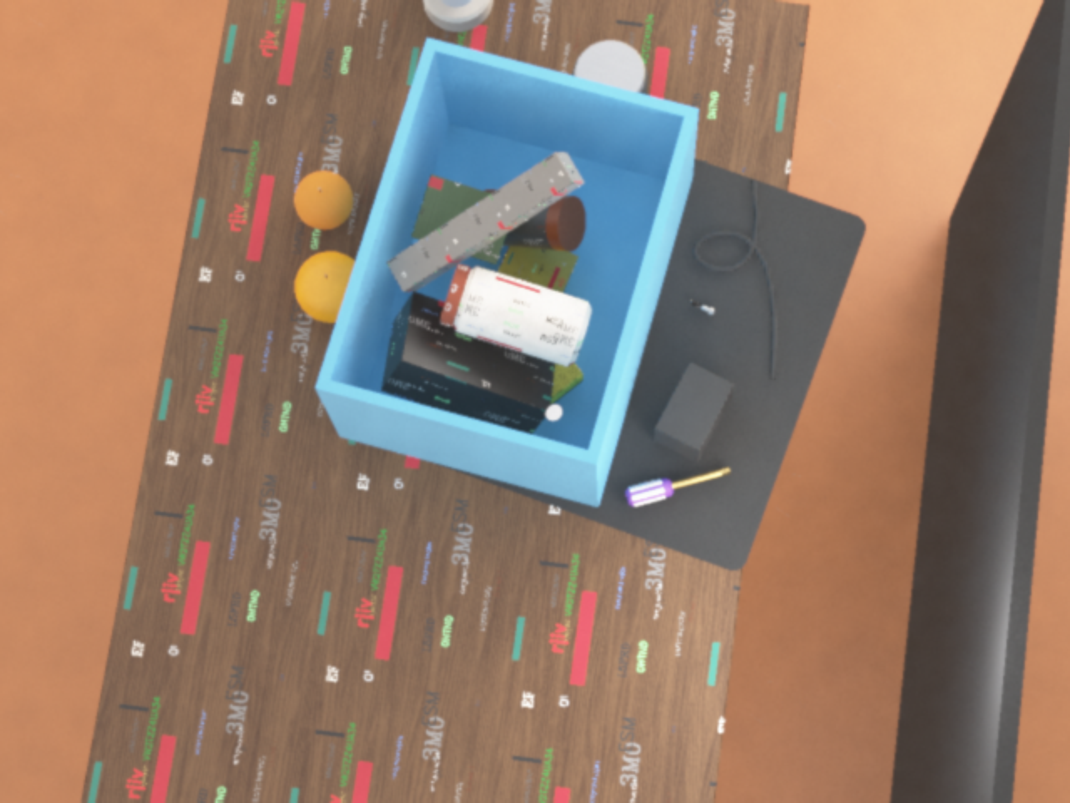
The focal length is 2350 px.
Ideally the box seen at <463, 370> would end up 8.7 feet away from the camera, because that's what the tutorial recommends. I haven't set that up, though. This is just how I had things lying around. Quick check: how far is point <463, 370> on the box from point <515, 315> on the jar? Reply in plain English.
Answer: In the real scene, point <463, 370> on the box and point <515, 315> on the jar are separated by 0.3 feet, point to point.
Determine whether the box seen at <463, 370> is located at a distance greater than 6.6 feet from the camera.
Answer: yes
